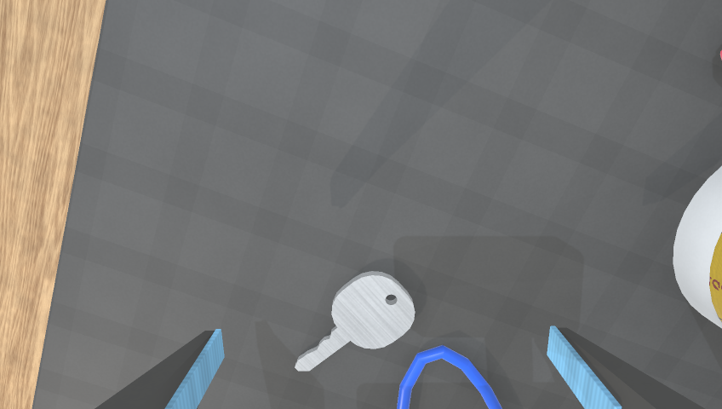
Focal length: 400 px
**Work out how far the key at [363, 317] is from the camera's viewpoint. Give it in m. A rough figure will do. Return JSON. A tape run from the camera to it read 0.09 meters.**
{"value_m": 0.09}

